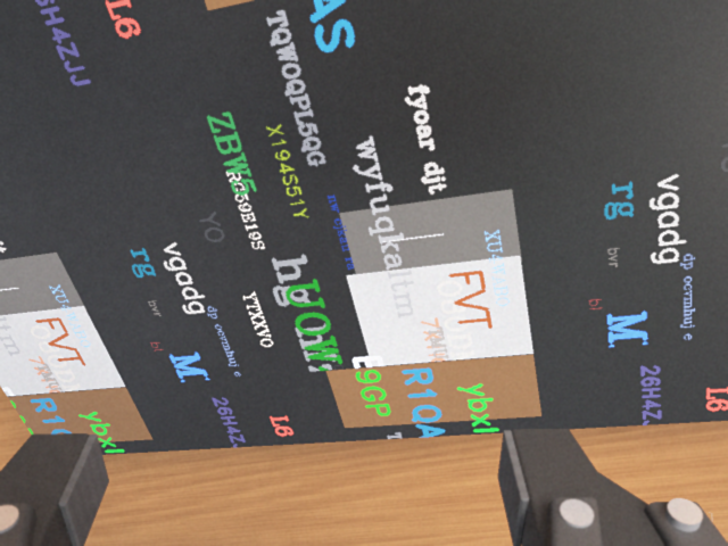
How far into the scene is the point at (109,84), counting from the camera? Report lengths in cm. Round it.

Estimated at 17 cm.

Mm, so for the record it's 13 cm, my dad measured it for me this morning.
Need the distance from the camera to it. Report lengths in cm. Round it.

It's 13 cm.

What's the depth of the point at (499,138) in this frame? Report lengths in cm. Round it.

That's 12 cm.

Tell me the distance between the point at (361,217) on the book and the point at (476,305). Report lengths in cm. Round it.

Straight line: 3 cm.

